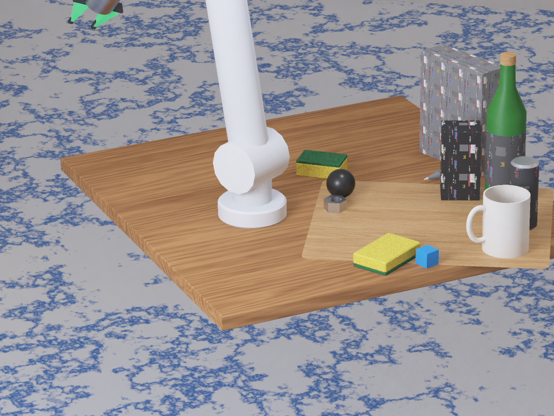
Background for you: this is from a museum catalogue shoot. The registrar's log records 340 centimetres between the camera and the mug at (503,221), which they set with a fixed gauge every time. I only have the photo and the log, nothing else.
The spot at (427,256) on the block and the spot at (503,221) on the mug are 12 centimetres apart.
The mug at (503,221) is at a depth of 340 centimetres.
